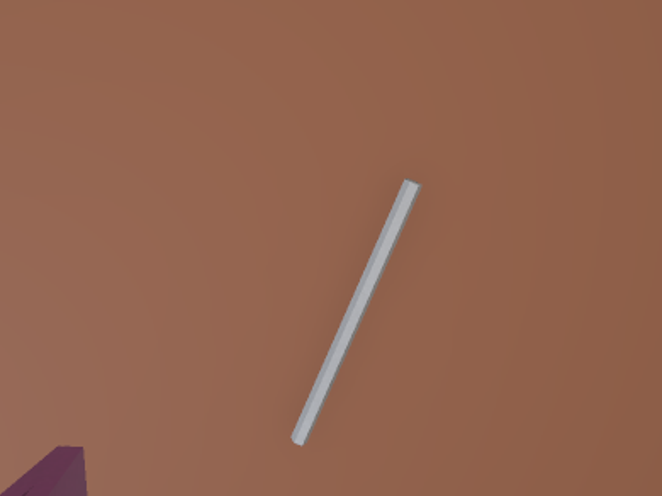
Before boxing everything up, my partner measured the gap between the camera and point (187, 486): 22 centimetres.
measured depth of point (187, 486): 22 centimetres
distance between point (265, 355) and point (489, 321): 7 centimetres
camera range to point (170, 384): 21 centimetres
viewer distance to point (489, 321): 20 centimetres
